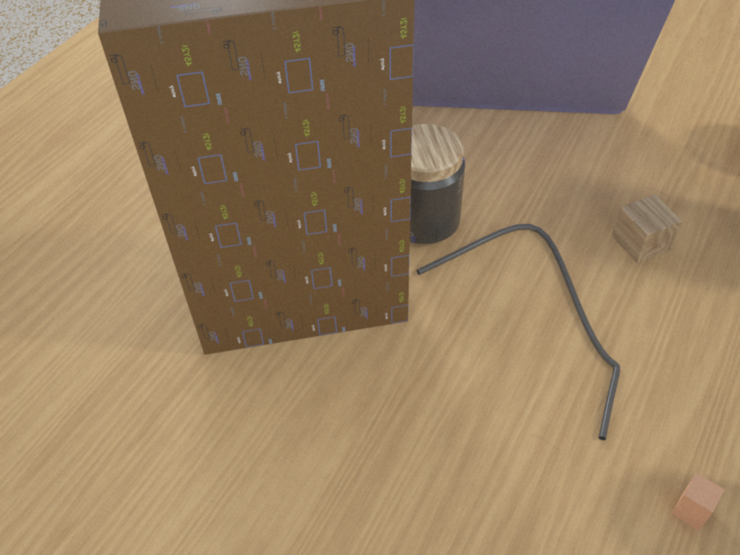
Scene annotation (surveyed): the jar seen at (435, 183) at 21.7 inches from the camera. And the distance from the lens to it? 21.7 inches
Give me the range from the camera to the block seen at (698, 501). 17.2 inches
